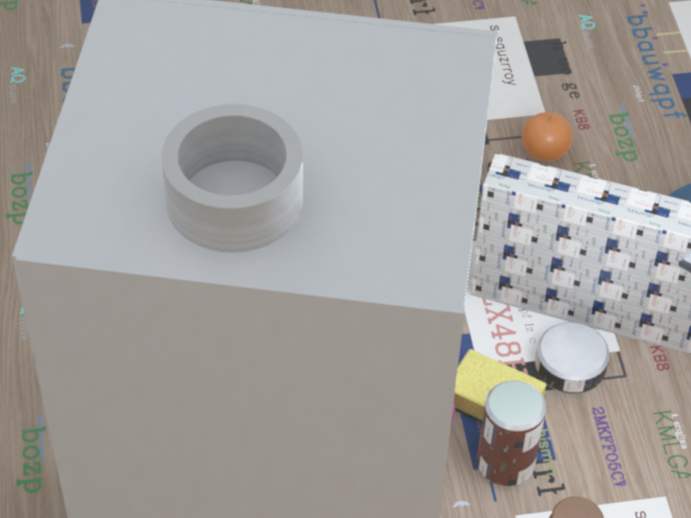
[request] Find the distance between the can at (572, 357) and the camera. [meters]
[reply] It's about 1.99 m away.
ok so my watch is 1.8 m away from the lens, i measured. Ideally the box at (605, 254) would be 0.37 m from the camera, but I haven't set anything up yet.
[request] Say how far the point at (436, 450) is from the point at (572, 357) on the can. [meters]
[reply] My estimate is 0.72 m.
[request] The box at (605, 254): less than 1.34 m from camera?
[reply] Nope.
